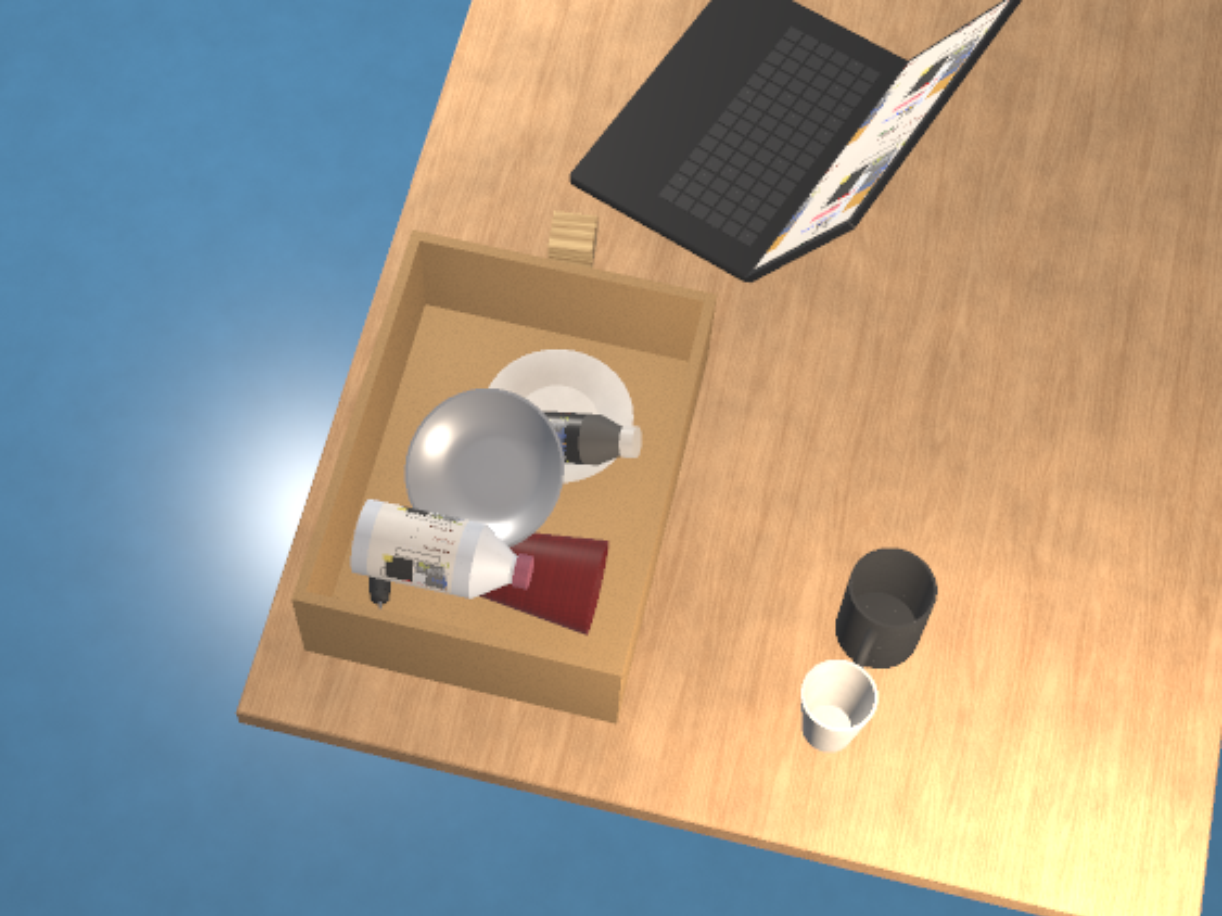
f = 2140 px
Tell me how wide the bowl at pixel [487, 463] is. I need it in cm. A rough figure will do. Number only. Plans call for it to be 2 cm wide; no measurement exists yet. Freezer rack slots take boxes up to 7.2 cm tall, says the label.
15
